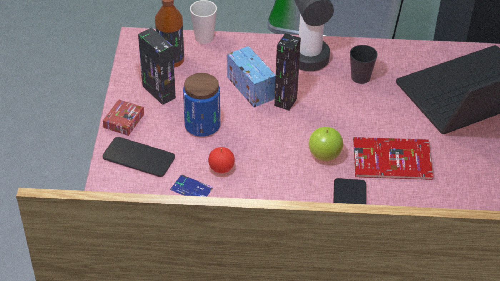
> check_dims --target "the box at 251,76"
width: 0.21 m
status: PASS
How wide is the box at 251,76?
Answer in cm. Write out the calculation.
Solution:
Physical size ~ 21.0 cm (your figure)
No estimate is needed, so the answer is 21.0 cm.
